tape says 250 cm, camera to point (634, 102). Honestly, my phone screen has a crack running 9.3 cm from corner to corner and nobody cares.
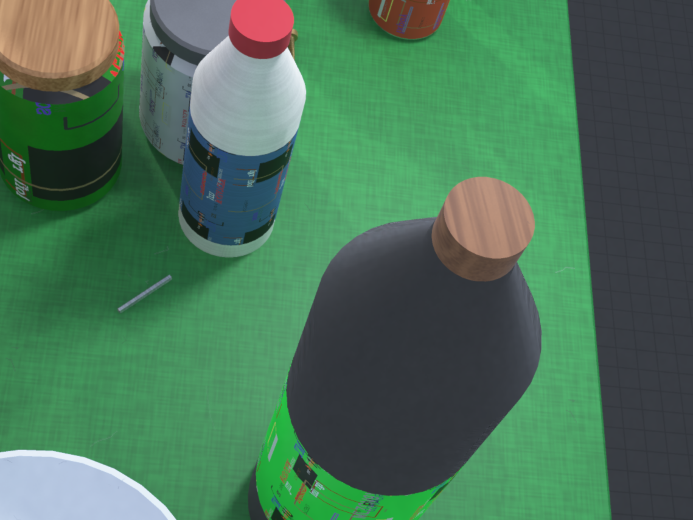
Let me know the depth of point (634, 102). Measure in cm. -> The stated value is 250 centimetres.
